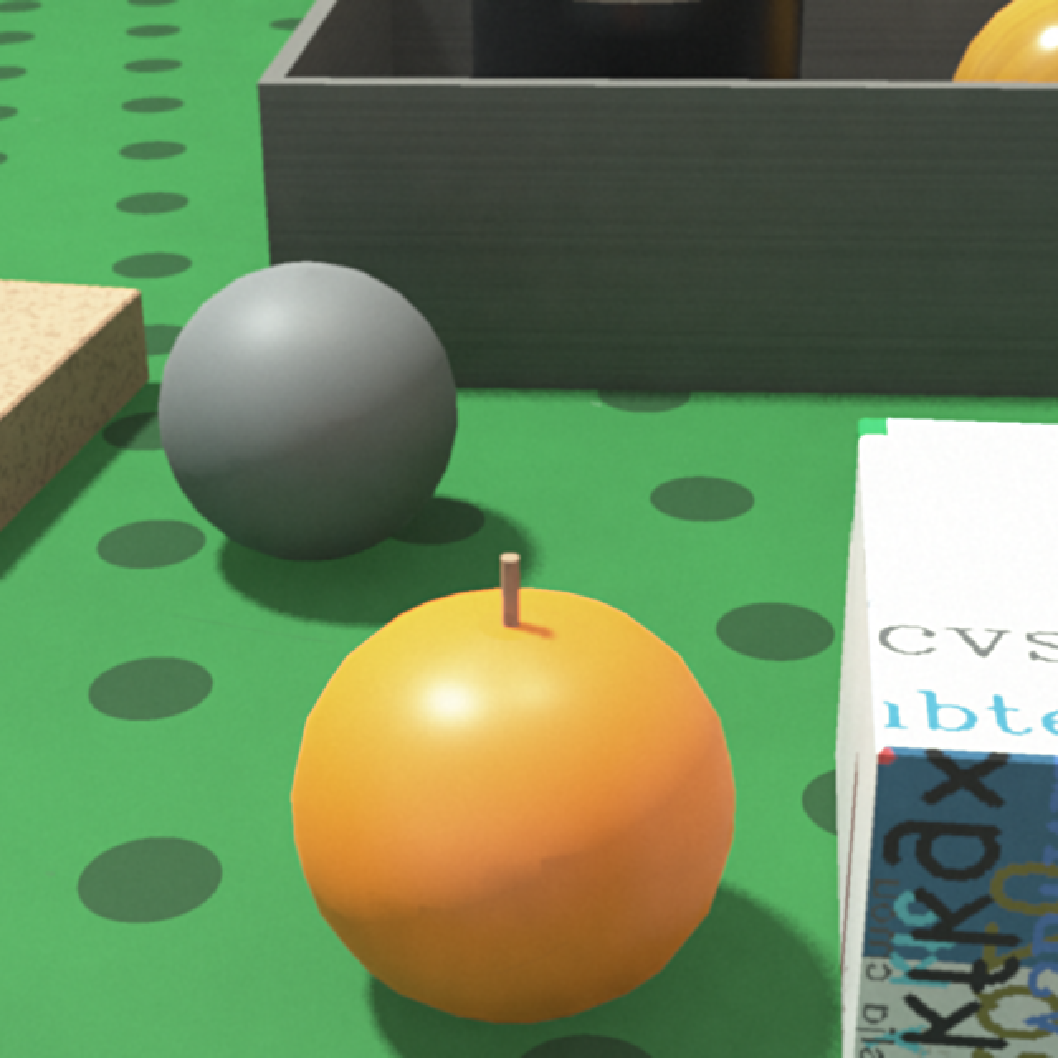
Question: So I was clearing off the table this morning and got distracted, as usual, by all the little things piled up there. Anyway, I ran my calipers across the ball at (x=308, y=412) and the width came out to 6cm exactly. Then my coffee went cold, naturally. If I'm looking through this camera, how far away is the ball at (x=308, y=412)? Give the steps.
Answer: Actual size ≈ 6.0 cm (from the question)
Edges: (159, 412), (457, 412)
Apparent size = 457 − 159 = 298 px
Focal length ≈ 2040 px
Depth = focal length × actual size ÷ apparent size = 2040 × 6.0 ÷ 298 = 41.1 cm
